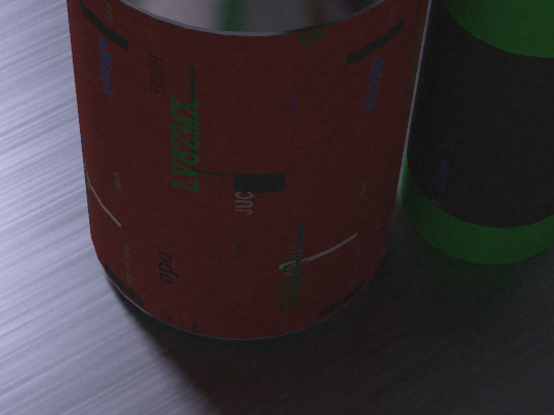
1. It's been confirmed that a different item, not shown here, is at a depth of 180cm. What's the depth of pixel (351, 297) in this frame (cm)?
~36cm
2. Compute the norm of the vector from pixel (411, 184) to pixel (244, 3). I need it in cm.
~11.2cm
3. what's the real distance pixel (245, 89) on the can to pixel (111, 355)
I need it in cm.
~9.6cm
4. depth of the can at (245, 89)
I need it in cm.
~28.5cm
